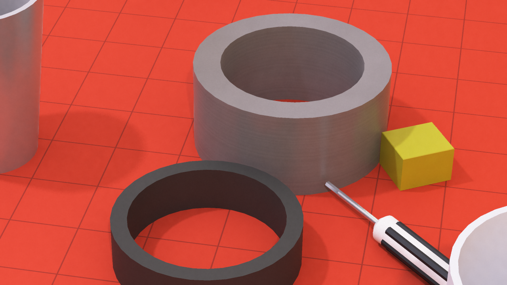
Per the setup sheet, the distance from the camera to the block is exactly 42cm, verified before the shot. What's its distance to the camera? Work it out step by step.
Distance from the camera ≈ 42.0 cm (as stated)
There's nothing to calculate: the depth is 42.0 cm.
